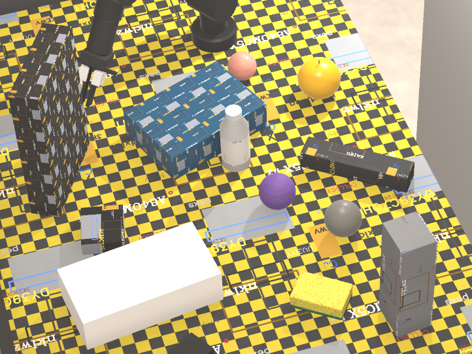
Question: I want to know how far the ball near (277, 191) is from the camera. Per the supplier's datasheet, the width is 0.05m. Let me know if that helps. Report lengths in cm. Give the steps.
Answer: True size ≈ 5.0 cm (your figure)
Edge pixels: (259, 191), (295, 191)
Size in the image = 295 - 259 = 36 px
Focal length ≈ 1620 px
Depth = focal length * true size / size in the image = 1620 * 5.0 / 36 = 225.0 cm
